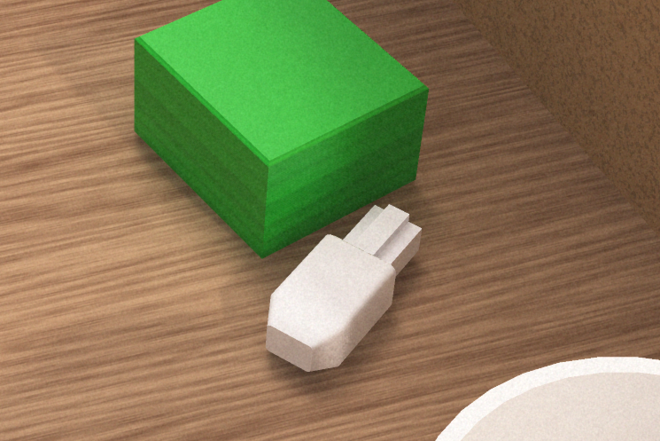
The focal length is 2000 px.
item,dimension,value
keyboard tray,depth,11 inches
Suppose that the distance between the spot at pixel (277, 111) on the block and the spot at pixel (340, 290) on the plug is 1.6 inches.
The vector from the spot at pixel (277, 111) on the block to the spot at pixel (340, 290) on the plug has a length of 1.6 inches.
